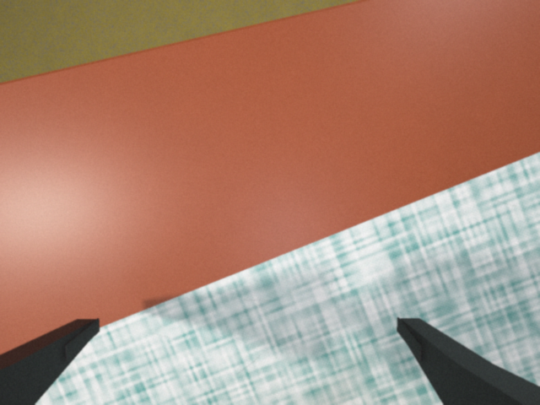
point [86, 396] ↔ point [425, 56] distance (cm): 20
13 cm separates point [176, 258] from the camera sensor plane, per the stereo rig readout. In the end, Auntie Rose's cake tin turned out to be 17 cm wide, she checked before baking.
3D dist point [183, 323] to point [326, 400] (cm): 7
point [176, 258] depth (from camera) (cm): 13
